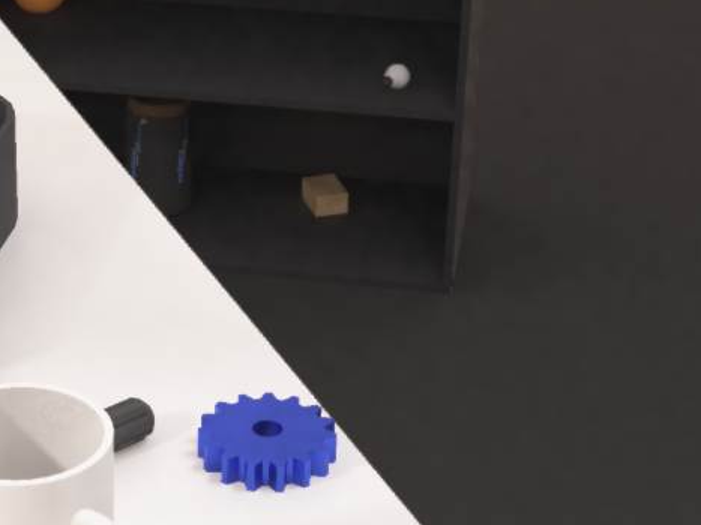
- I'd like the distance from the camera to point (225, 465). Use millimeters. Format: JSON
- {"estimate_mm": 1010}
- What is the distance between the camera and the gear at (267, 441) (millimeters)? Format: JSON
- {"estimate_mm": 1021}
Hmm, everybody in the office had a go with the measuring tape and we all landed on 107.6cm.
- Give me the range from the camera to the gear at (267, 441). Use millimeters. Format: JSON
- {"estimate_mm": 1076}
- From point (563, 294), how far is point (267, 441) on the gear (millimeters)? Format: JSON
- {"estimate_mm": 1632}
